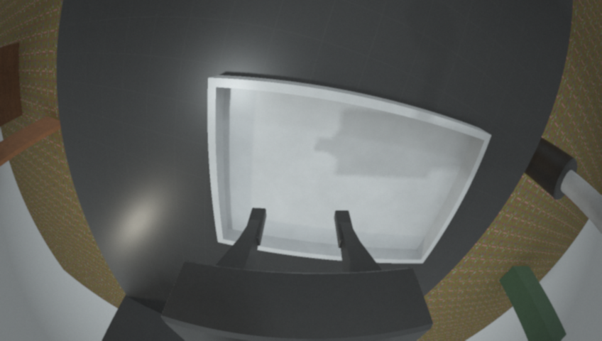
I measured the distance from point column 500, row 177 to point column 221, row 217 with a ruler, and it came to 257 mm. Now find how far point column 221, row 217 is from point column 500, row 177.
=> 257 mm
